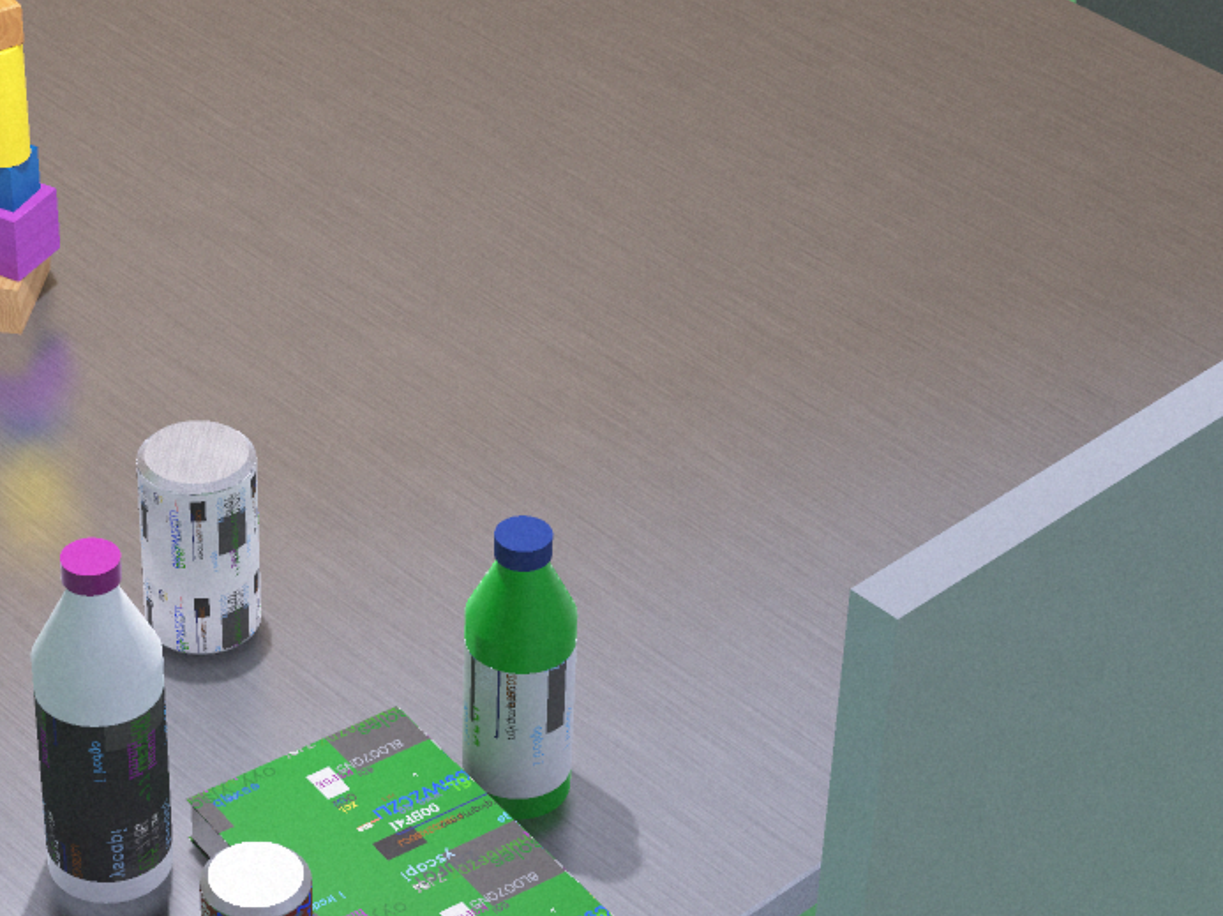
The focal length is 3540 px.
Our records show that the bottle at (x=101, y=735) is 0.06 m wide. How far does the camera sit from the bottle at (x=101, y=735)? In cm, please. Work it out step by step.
Physical size ≈ 6.0 cm, as given
Edges: (37, 724), (165, 717)
Size in the image = √((165 − 37)² + (724 − 717)²) = 128 px
Depth = focal length × physical size / size in the image = 3540 × 6.0 / 128 = 165.9 cm
